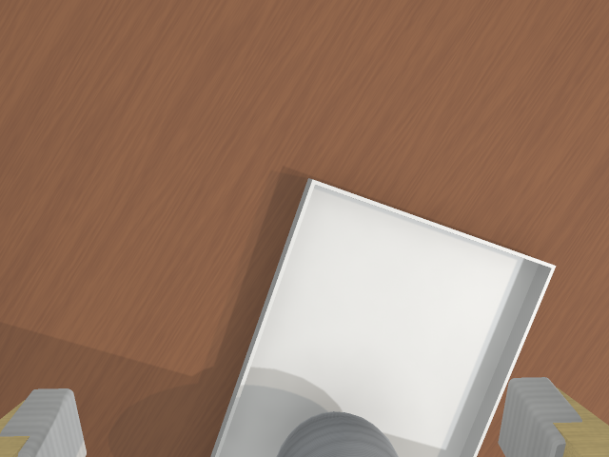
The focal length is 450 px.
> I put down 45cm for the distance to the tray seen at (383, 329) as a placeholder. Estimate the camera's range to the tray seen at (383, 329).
Roughly 25.7cm
